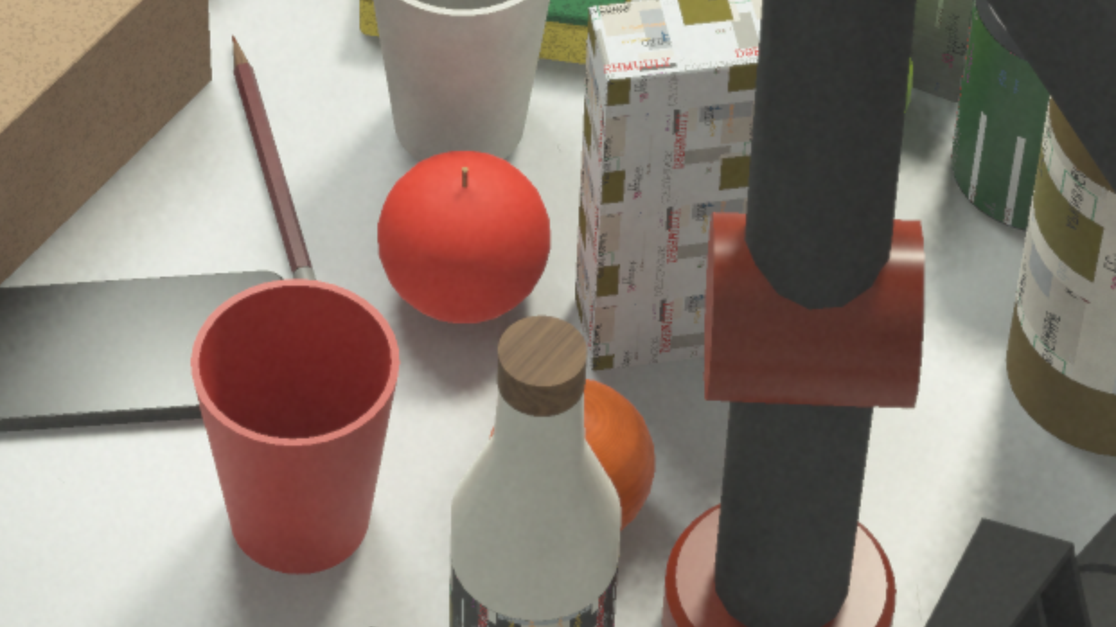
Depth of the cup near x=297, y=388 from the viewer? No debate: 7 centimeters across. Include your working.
Real span = 7.0 cm, as given
Opposite edges: (211, 447), (393, 402)
Apparent span = √((393 - 211)² + (447 - 402)²) = 187 px
Focal length ≈ 4250 px
Distance from the camera = focal length · real span / apparent span = 4250 · 7.0 / 187 = 159.1 cm
